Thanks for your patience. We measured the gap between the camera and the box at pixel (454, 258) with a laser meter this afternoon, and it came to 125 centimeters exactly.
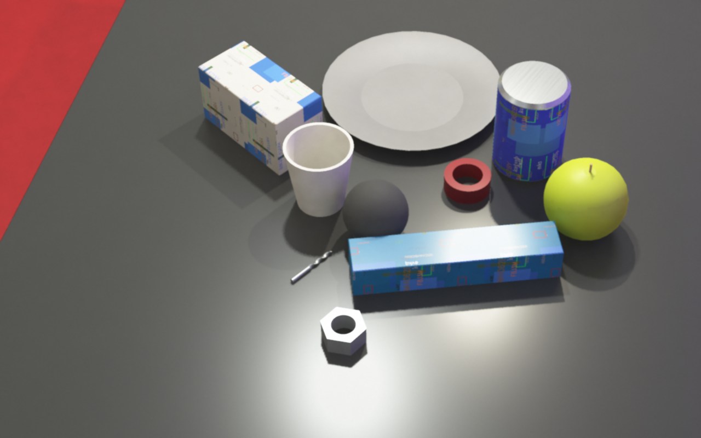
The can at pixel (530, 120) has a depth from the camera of 130 centimeters.
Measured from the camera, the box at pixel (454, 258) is 125 centimeters away.
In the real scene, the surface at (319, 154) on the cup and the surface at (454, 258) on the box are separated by 19 centimeters, point to point.
